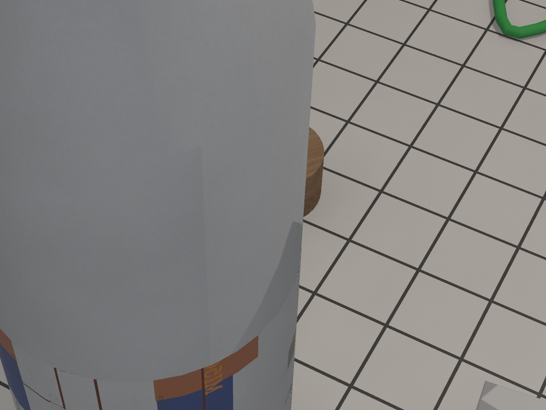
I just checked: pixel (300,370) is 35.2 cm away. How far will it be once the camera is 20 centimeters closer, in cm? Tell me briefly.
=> That comes to 15.2 centimeters.
